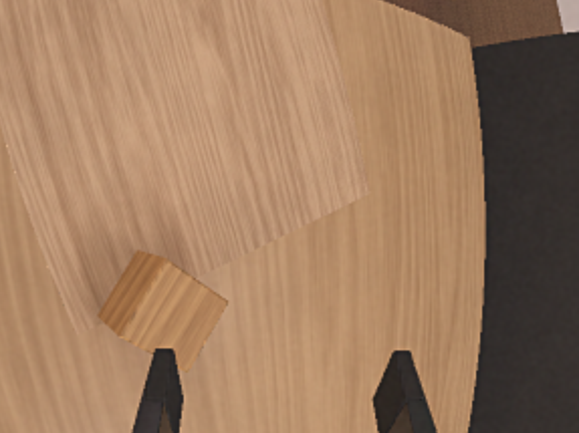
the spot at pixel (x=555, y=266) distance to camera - 50 centimeters.
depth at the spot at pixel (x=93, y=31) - 19 centimeters.
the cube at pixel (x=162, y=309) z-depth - 18 centimeters.
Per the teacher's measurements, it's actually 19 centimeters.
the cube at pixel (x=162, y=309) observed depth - 19 centimeters.
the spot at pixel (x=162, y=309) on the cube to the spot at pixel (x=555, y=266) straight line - 55 centimeters.
